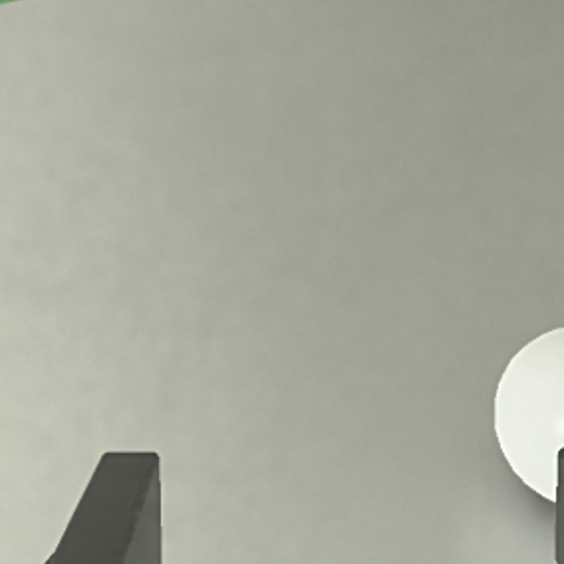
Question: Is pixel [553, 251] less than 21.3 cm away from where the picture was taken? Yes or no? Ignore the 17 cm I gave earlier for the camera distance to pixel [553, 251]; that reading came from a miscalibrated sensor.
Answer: No.

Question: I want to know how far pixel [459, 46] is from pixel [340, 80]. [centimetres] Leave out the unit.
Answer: 4.9

